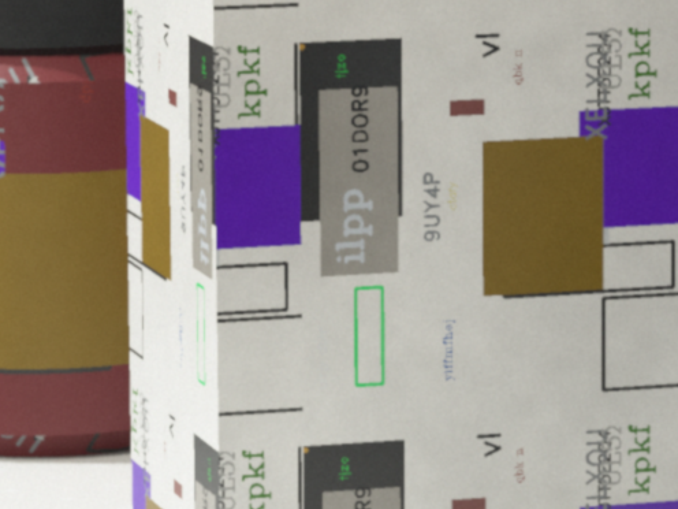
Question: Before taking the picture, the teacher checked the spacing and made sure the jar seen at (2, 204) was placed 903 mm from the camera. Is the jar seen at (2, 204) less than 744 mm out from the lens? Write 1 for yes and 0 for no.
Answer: 0

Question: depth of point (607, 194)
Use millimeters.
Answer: 778 mm.

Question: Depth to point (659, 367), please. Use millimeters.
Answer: 784 mm.

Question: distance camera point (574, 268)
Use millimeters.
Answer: 778 mm.

